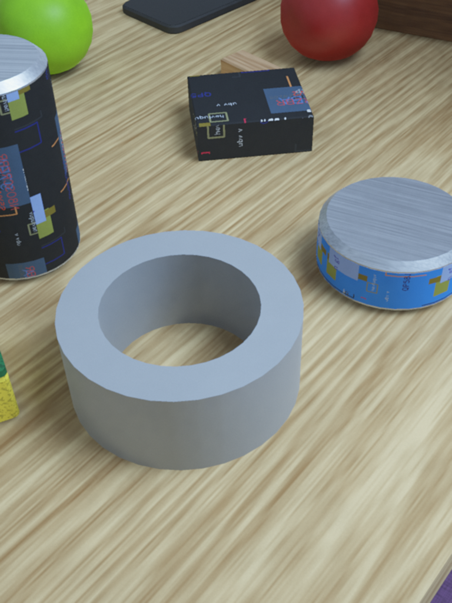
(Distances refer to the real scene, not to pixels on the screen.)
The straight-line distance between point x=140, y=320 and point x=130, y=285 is 1 in.
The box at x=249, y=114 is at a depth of 21.3 in.
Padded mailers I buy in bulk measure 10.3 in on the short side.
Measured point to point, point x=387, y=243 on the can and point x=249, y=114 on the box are 6.5 in apart.
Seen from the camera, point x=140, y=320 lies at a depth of 16.6 in.
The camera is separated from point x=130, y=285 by 15.8 in.
